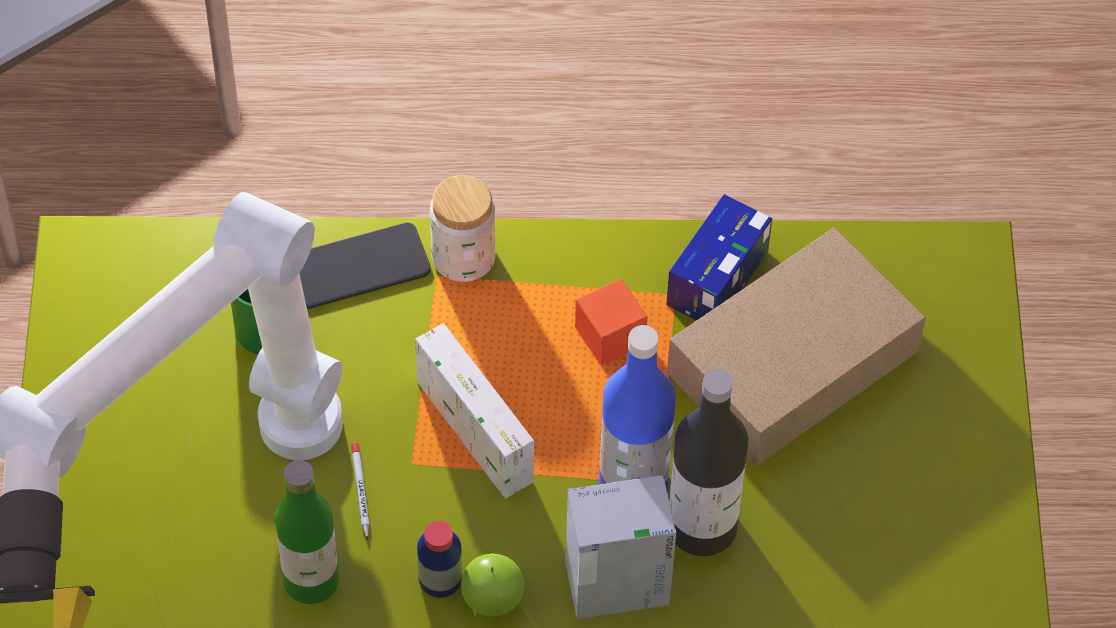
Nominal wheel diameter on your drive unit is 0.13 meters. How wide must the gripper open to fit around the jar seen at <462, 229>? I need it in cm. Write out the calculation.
Distance ≈ 344.9 cm
Edges: (430, 228), (494, 228)
Apparent span = 494 - 430 = 64 px
Focal length ≈ 3090 px
Real span = distance * apparent span / focal length = 344.9 * 64 / 3090 = 7.1 cm
